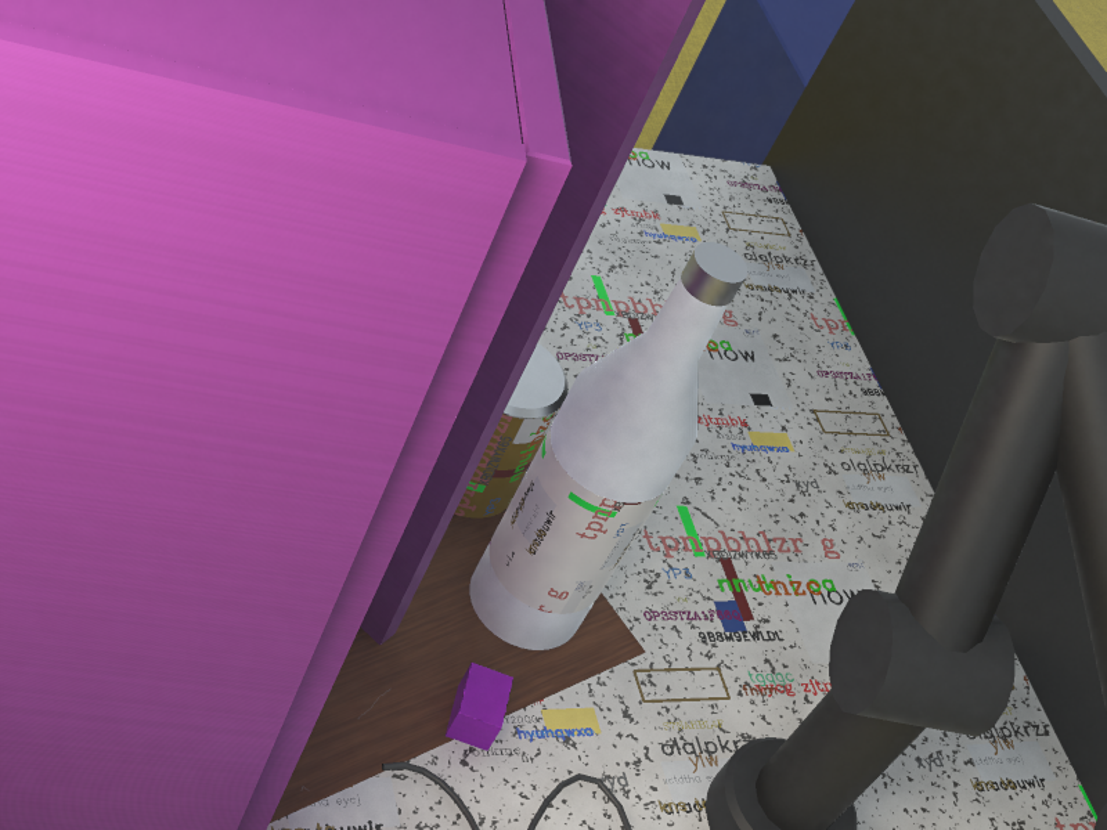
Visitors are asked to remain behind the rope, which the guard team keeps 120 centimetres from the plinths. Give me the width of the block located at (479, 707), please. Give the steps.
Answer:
Distance from the camera ≈ 88.8 cm
Edges: (455, 698), (504, 714)
Size in pixels = √((504 - 455)² + (714 - 698)²) = 52 px
Focal length ≈ 1540 px
Physical size = distance from the camera × size in pixels / focal length = 88.8 × 52 / 1540 = 3.0 cm
